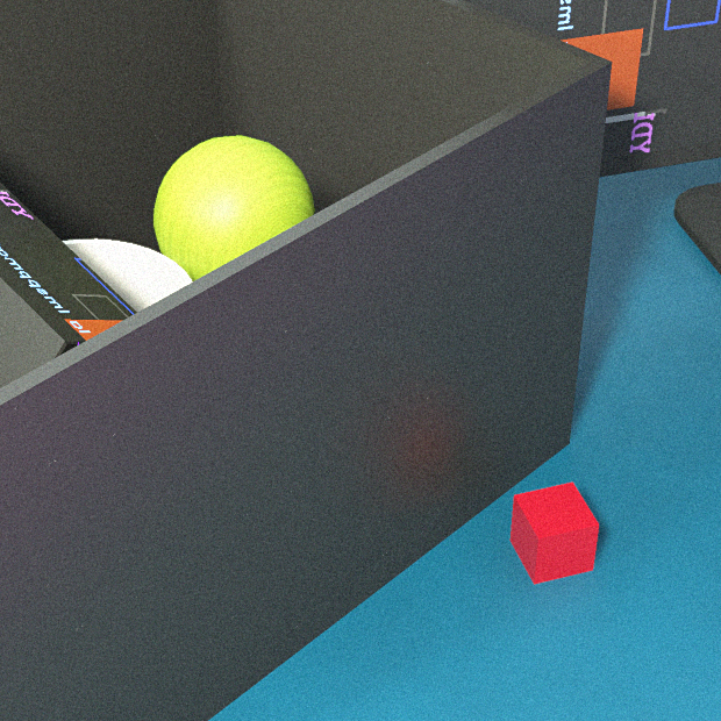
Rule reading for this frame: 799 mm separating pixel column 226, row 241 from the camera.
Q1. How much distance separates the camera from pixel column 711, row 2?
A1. The camera is 983 mm from pixel column 711, row 2.

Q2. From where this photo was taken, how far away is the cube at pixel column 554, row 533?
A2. The camera is 883 mm from the cube at pixel column 554, row 533.

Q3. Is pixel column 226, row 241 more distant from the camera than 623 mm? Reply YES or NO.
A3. YES.

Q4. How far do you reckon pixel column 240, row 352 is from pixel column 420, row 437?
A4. Straight line: 180 mm.

